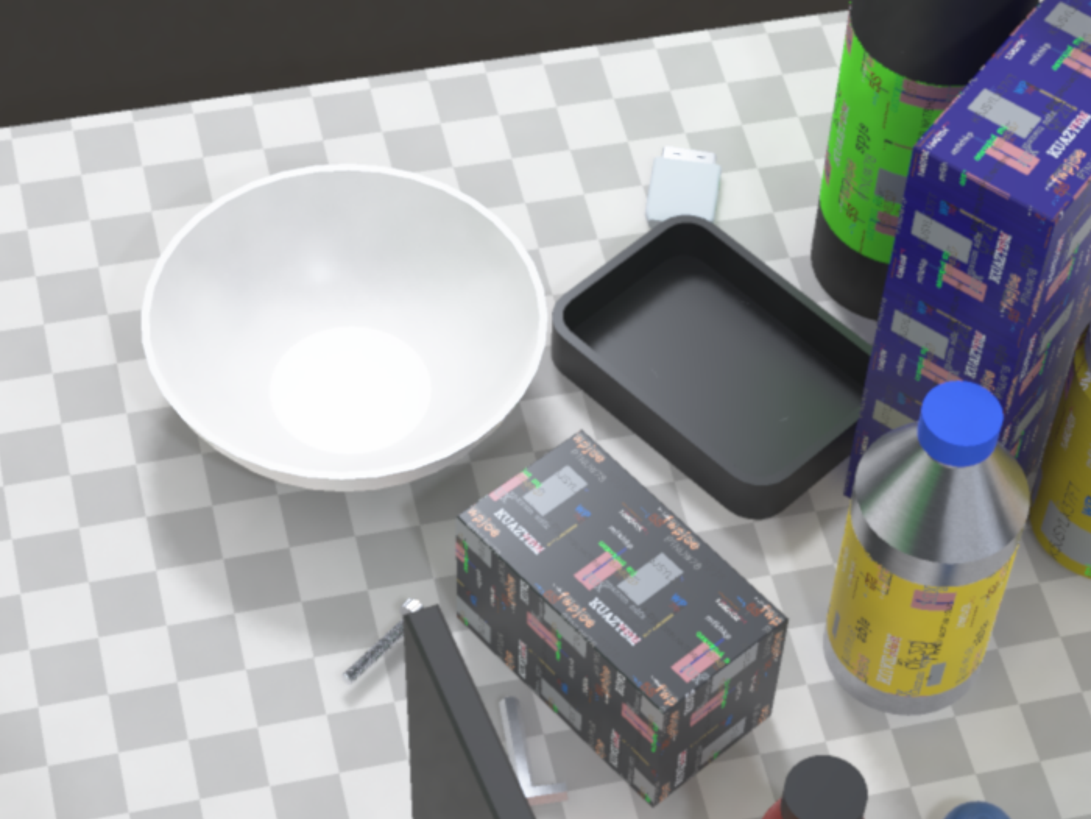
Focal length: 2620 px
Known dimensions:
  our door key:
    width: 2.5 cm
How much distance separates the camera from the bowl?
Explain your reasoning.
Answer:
Physical size ≈ 16.9 cm
Edges: (142, 327), (544, 327)
Size in pixels = 544 - 142 = 402 px
Distance from the camera = focal length * physical size / size in pixels = 2620 * 16.9 / 402 = 110.1 cm
